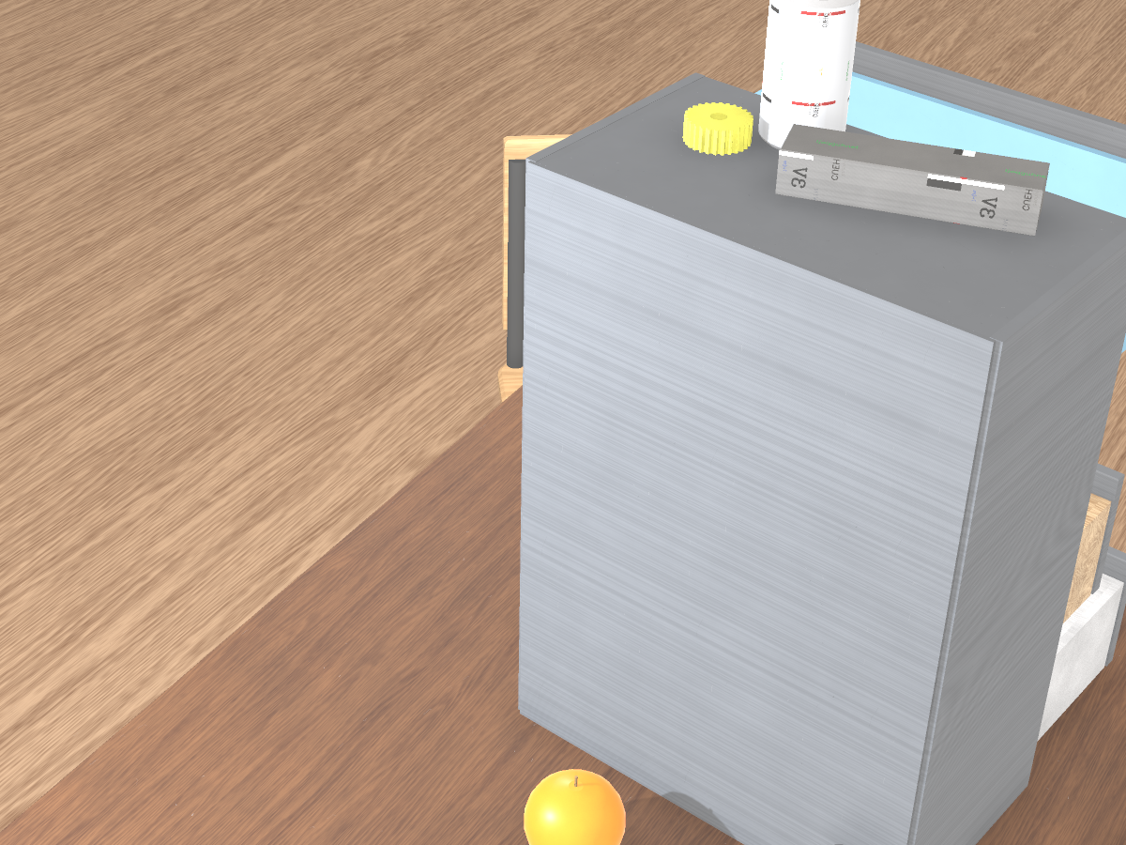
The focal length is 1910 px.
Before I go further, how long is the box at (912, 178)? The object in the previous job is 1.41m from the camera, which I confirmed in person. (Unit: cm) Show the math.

Depth ≈ 135.1 cm
Edge pixels: (779, 157), (1042, 199)
Size in pixels = √((1042 − 779)² + (199 − 157)²) = 266 px
Physical size = depth × size in pixels ÷ focal length = 135.1 × 266 ÷ 1910 = 18.8 cm
